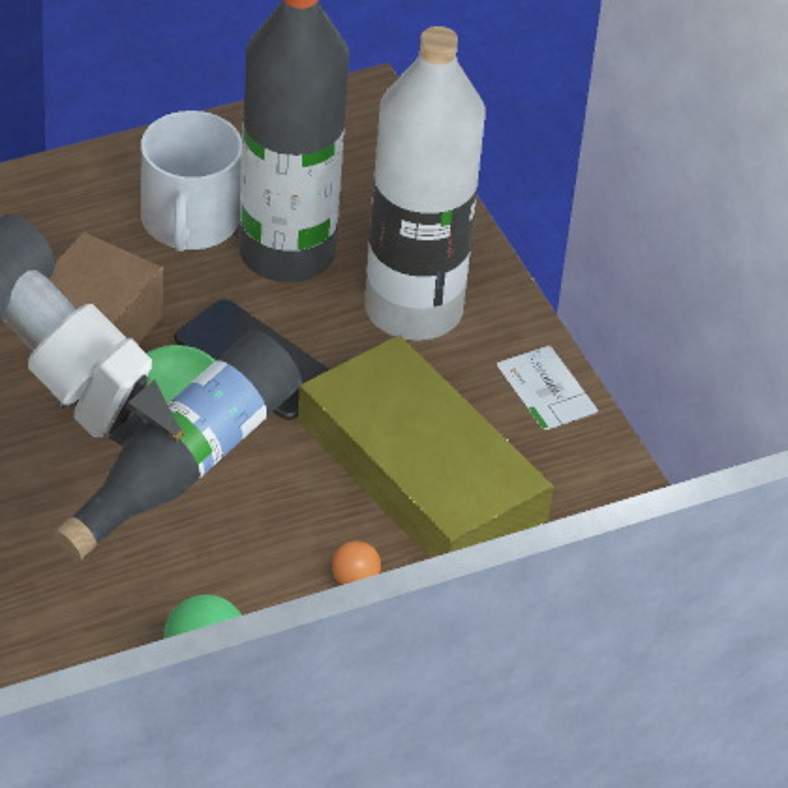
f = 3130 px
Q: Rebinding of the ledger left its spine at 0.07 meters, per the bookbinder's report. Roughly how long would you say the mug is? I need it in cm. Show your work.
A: Depth: about 283.0 cm
Edge pixels: (191, 111), (191, 248)
Span in pixels = 248 - 111 = 137 px
Actual span = depth * span in pixels / focal length = 283.0 * 137 / 3130 = 12.4 cm
